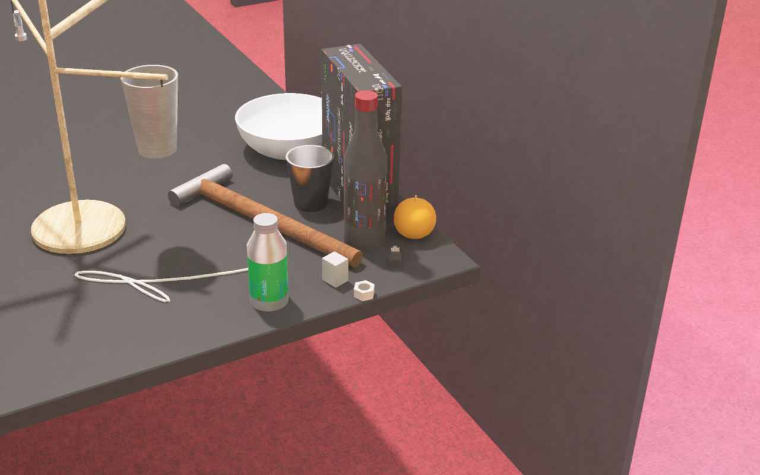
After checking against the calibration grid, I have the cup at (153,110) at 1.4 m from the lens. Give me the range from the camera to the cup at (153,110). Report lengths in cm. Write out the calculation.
Distance from the camera ≈ 140.0 cm (your figure)
There's nothing to calculate: the depth is 140.0 cm.
